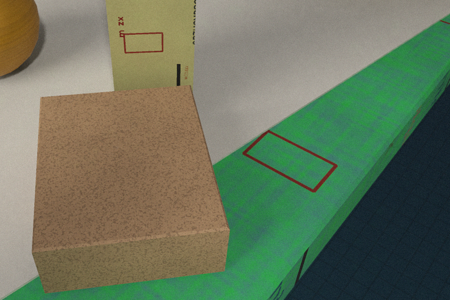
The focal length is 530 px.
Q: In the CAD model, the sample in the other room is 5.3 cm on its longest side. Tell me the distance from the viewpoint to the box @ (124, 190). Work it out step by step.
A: Actual size ≈ 6.5 cm
Opposite edges: (35, 196), (214, 174)
Apparent size = √((214 − 35)² + (196 − 174)²) = 180 px
Depth = focal length × actual size / apparent size = 530 × 6.5 / 180 = 19.1 cm
